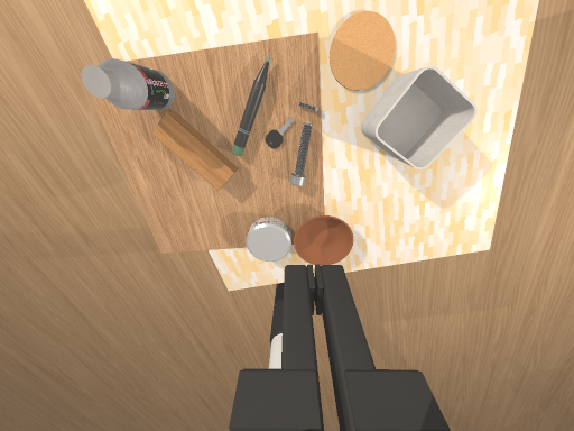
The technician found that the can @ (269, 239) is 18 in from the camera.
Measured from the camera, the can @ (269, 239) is 18 in away.
